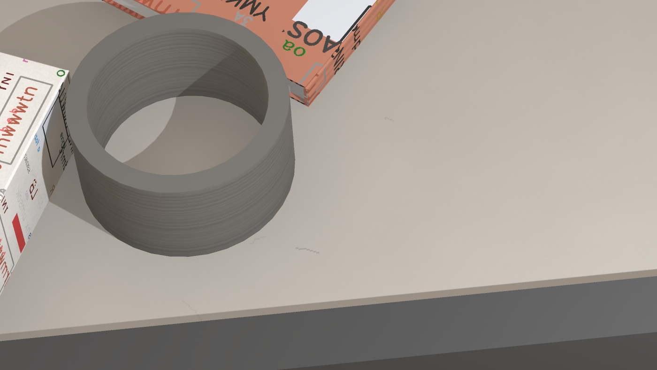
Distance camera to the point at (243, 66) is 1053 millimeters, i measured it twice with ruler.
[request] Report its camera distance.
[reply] 1053 millimeters
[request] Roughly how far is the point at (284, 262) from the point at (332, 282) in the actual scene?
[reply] approximately 25 millimeters
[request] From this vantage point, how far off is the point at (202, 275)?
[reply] approximately 1032 millimeters
